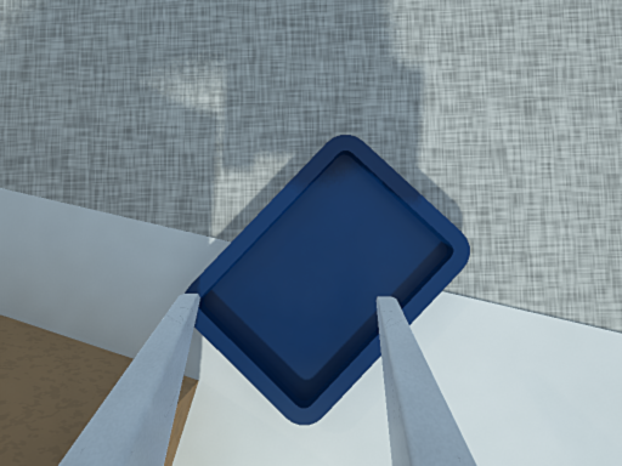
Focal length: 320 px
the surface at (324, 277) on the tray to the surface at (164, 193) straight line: 96 millimeters
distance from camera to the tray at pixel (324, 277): 164 millimeters
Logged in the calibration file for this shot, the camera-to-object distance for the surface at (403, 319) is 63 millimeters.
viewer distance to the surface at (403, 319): 63 millimeters
